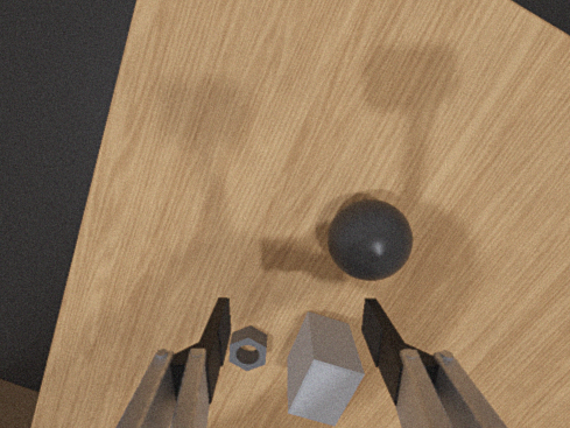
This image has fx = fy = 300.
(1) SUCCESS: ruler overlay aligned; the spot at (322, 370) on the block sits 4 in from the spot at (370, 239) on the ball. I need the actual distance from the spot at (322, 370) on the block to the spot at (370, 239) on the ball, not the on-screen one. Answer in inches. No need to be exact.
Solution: 4
